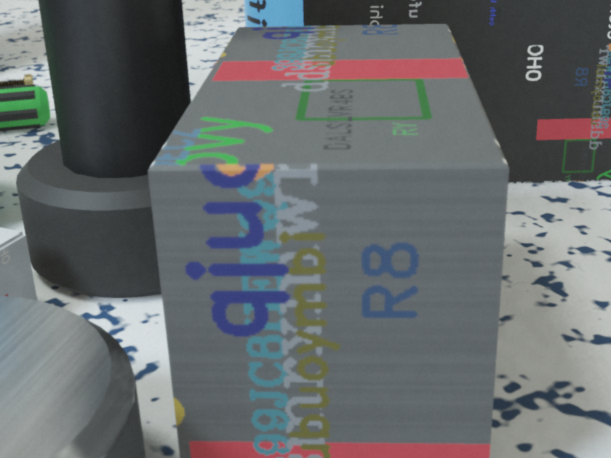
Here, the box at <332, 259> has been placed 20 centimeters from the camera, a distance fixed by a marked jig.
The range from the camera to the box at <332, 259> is 20 centimeters.
